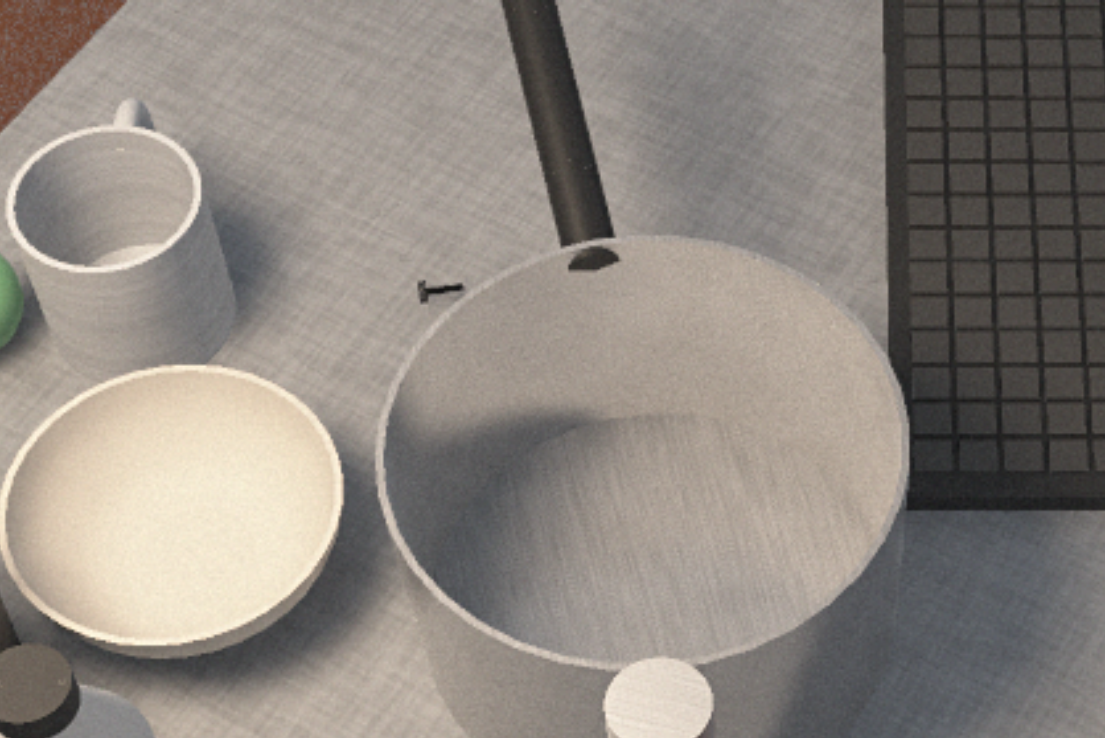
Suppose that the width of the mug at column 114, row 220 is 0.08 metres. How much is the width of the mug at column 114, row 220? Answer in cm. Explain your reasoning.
Actual size = 8.0 cm (as stated)
So the width is 8.0 cm.
